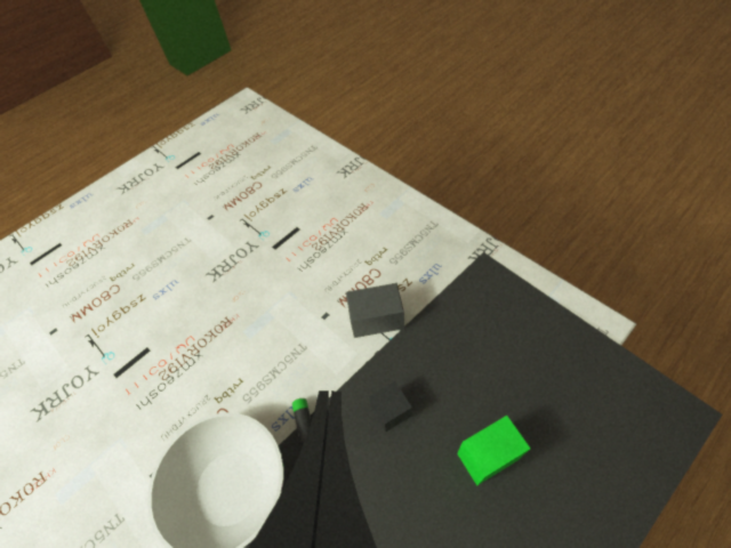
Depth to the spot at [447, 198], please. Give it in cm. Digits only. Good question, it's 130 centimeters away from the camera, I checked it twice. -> 130
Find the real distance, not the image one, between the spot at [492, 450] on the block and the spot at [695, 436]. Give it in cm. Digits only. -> 17.5
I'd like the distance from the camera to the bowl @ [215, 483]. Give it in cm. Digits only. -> 36.5
